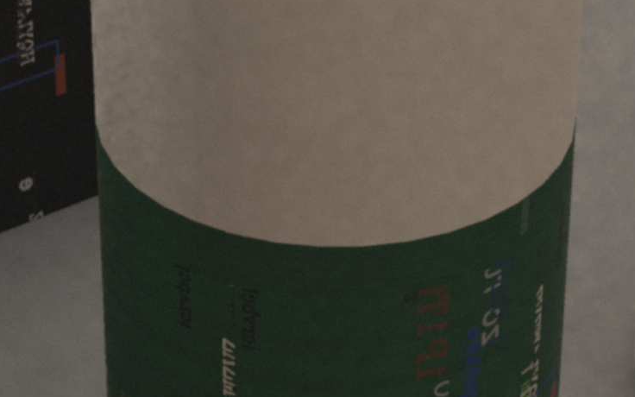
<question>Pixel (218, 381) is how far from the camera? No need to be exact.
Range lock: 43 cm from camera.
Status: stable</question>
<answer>43 cm.</answer>
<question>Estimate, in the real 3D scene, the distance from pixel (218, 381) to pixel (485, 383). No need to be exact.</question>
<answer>About 4 cm.</answer>
